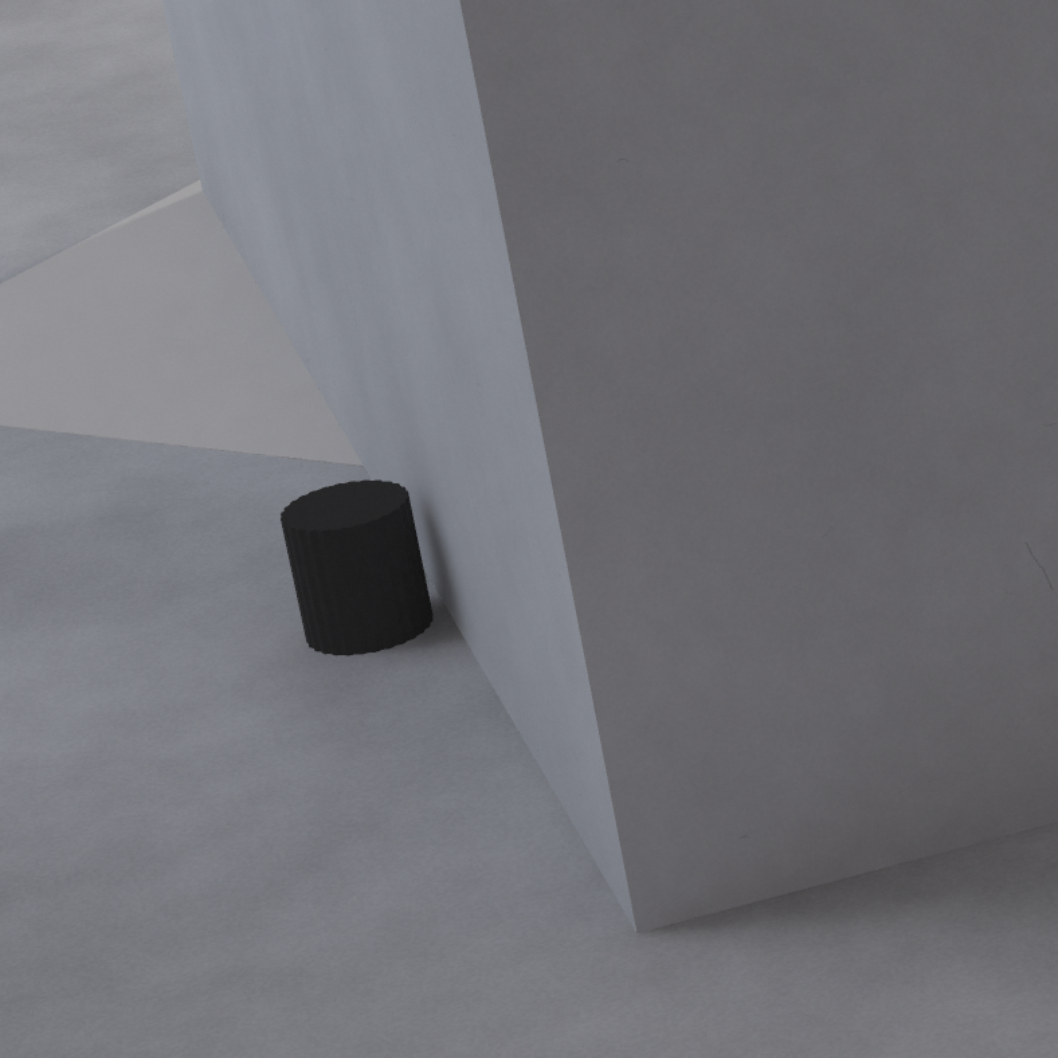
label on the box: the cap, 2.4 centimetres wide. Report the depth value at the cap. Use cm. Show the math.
Physical span ≈ 2.4 cm (as stated)
Opposite edges: (294, 580), (420, 555)
Span in pixels = √((420 − 294)² + (580 − 555)²) = 128 px
Focal length ≈ 5170 px
Distance from the camera = focal length × physical span / span in pixels = 5170 × 2.4 / 128 = 96.9 cm
